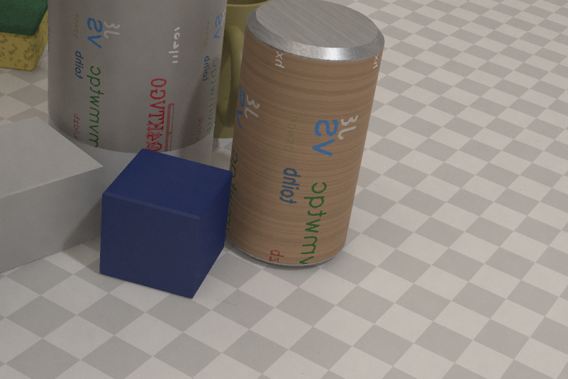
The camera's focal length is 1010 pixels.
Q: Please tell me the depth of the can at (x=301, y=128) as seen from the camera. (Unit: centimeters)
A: 47.1 centimetres
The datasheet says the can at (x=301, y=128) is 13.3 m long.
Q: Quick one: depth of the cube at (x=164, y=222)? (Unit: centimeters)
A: 46.6 centimetres
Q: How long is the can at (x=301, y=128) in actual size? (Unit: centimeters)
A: It looks closer to 13.3 centimetres, so I'd double-check that 13.3 m.
